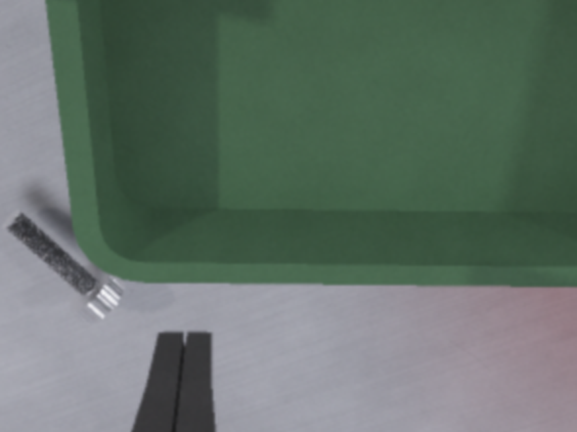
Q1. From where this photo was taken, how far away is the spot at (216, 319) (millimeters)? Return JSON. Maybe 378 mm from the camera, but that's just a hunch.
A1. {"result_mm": 278}

